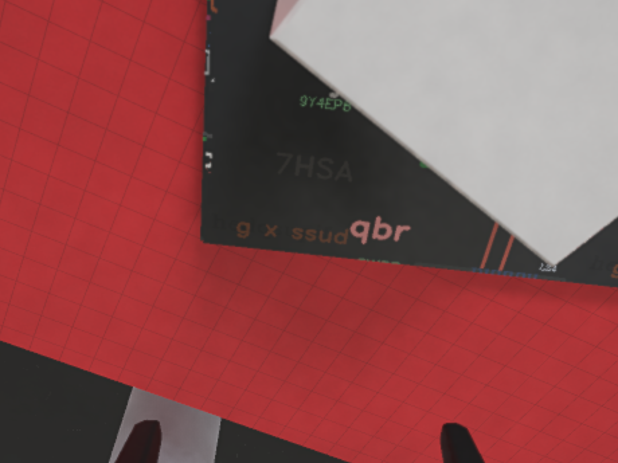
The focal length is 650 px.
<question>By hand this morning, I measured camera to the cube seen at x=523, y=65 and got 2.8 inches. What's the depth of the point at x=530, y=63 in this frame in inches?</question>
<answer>About 2.8 inches.</answer>
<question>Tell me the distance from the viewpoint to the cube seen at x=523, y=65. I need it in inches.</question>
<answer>2.8 inches.</answer>
